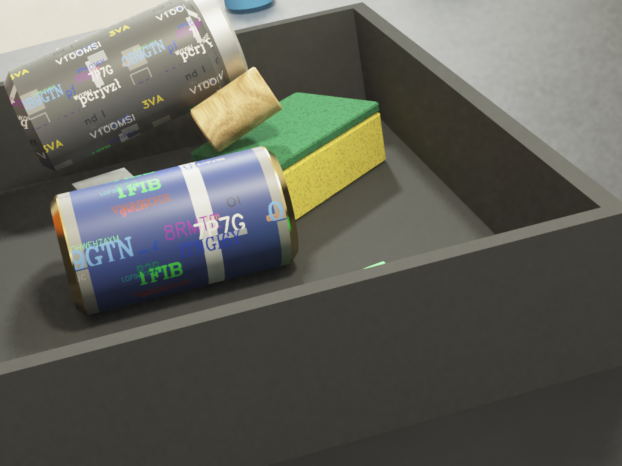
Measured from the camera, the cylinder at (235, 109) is 75 cm away.
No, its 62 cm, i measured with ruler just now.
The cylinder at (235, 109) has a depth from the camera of 62 cm.
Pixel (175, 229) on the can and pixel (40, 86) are 12 cm apart.
